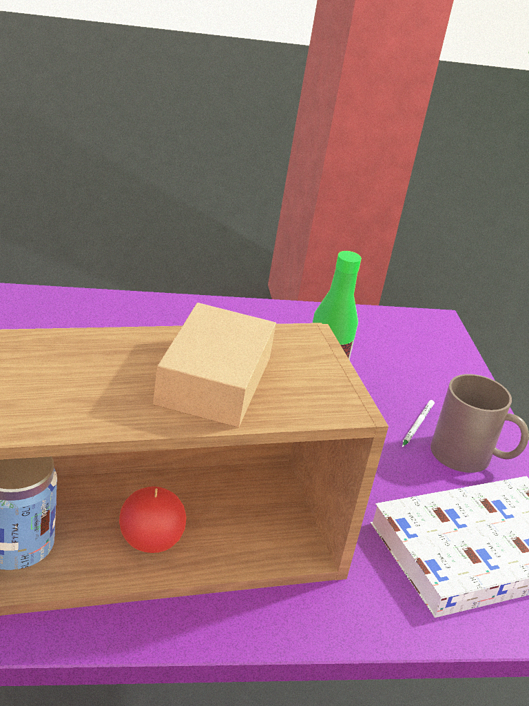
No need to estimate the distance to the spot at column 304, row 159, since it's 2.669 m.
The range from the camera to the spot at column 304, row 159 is 2.669 m.
